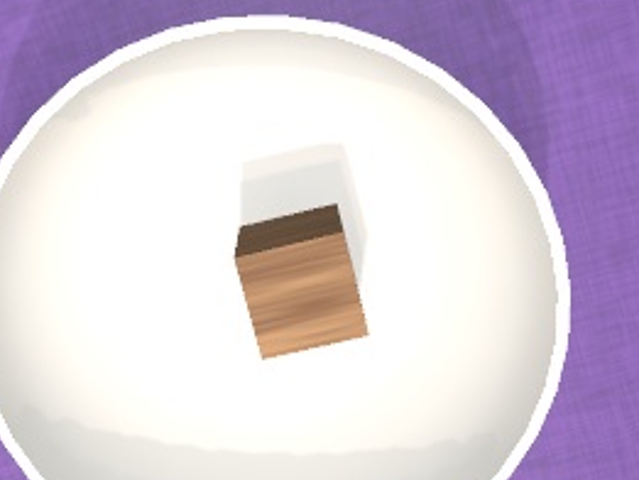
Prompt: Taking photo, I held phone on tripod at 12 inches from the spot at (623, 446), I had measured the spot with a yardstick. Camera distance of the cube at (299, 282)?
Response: The camera is 9.7 inches from the cube at (299, 282).

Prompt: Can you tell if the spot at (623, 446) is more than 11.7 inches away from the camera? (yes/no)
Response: Yes.

